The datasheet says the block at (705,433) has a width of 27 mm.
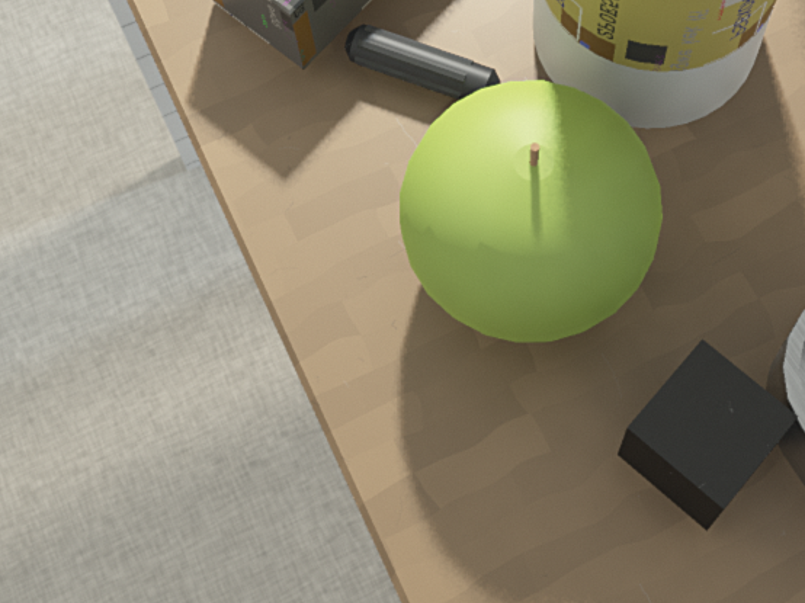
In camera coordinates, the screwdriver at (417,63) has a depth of 382 mm.
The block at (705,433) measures 27 mm across.
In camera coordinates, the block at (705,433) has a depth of 326 mm.
